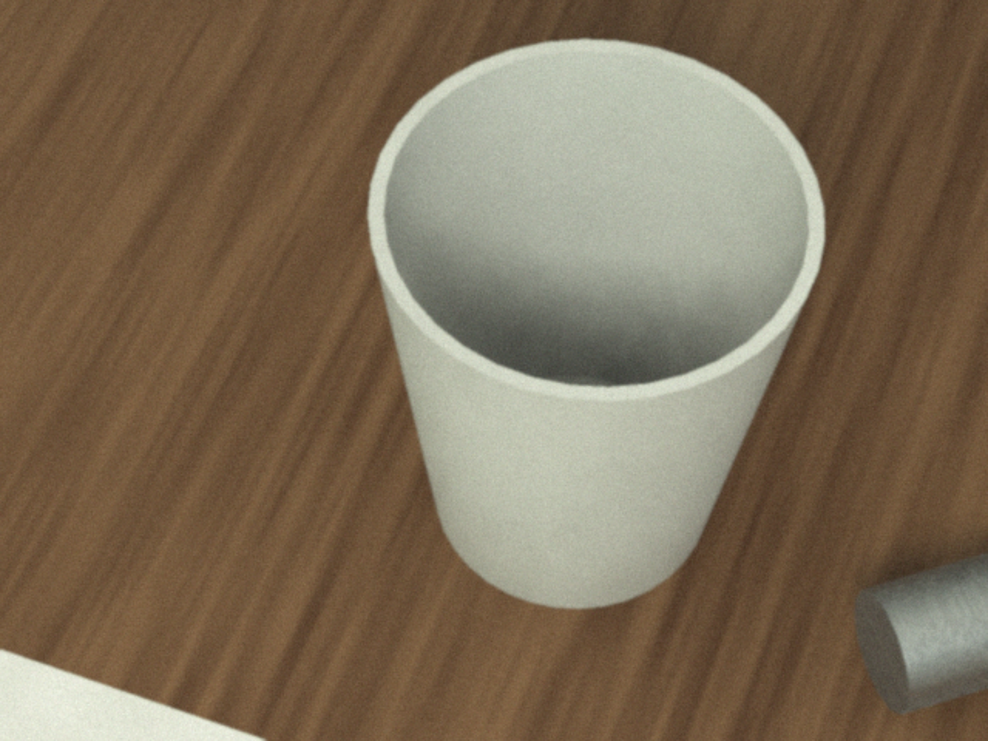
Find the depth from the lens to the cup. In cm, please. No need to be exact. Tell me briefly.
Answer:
Close to 57 cm.
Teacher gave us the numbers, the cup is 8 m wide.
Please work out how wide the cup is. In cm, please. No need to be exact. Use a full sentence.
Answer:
It looks closer to 8 cm, so I'd double-check that 8 m.
